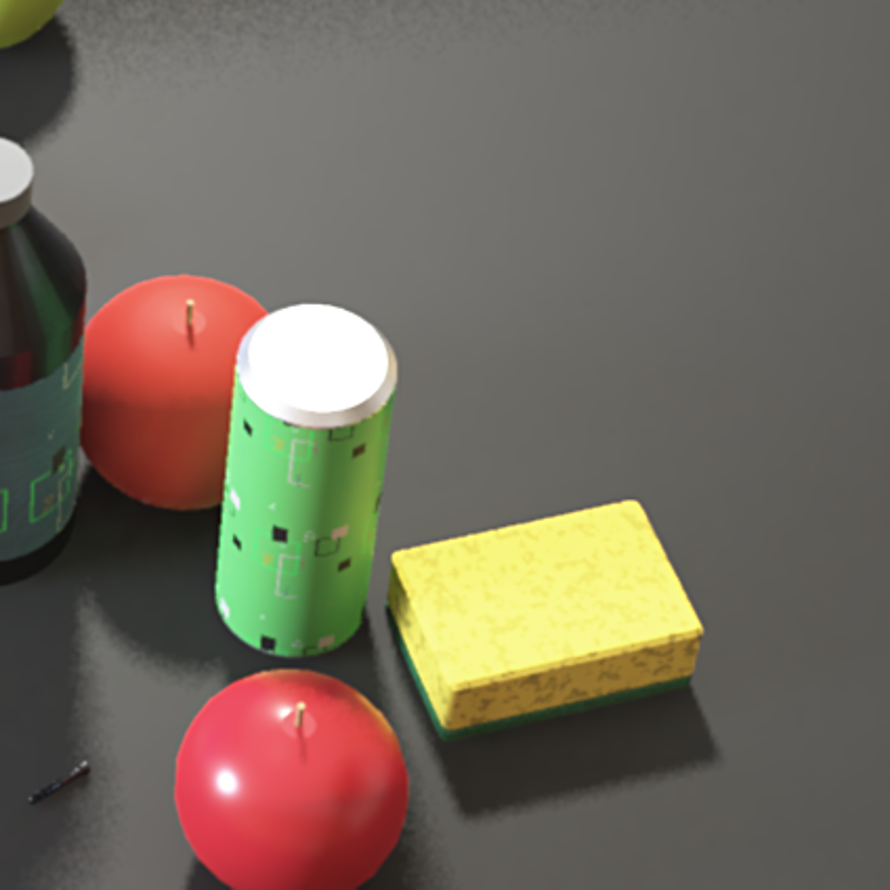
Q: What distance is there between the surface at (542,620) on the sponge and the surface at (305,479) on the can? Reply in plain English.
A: It comes to 0.11 m.
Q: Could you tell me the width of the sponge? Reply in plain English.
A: About 0.07 m across.
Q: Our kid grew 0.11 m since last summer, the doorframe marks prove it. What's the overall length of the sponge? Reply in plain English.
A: Somewhere around 0.1 m.
